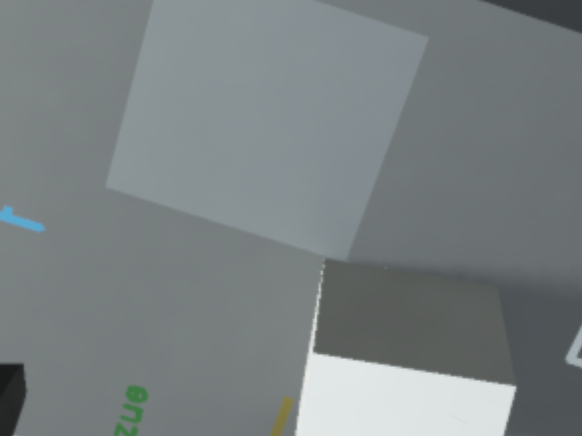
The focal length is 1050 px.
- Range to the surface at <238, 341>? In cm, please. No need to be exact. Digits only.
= 24
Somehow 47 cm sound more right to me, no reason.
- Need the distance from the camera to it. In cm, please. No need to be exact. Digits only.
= 24
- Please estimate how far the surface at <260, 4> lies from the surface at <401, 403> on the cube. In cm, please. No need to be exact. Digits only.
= 8
